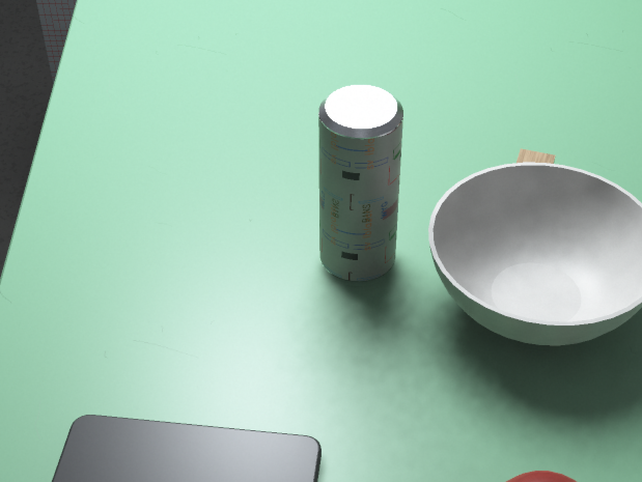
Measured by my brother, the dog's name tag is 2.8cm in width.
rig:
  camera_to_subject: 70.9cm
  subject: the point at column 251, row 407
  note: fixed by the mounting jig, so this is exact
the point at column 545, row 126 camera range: 91cm.
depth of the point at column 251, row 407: 70.9cm.
